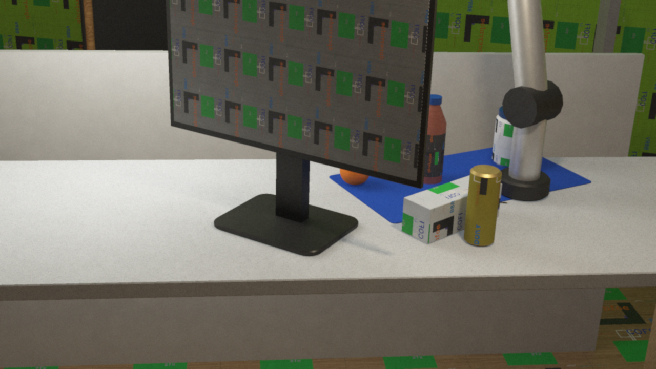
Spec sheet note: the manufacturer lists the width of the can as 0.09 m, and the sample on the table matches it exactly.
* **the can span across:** 0.09 m
